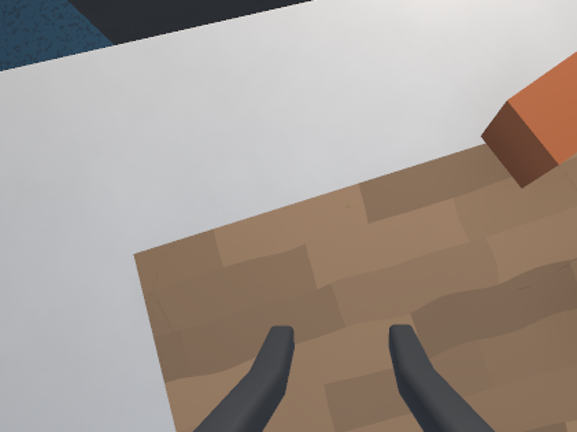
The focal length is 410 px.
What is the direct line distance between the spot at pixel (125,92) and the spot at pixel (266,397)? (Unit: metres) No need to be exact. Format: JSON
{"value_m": 0.21}
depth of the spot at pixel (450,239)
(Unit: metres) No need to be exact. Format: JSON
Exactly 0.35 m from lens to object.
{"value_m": 0.35}
